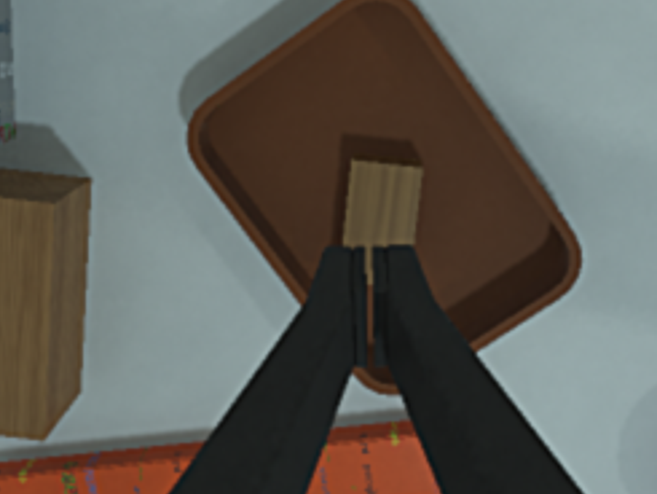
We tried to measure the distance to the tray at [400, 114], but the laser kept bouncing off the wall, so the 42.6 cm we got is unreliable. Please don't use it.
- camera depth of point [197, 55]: 40.3 cm
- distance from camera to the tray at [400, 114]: 40.1 cm
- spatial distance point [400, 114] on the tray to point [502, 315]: 9.9 cm
